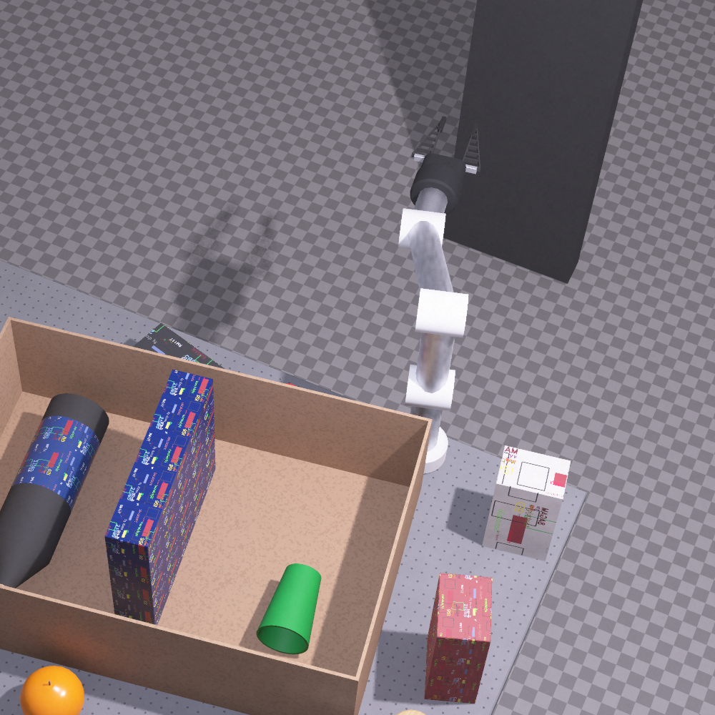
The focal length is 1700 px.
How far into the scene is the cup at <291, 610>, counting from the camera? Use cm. About 221cm from the camera.
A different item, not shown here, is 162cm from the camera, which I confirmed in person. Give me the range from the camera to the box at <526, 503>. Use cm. The depth is 226cm.
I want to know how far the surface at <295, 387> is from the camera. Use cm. 230cm from the camera.
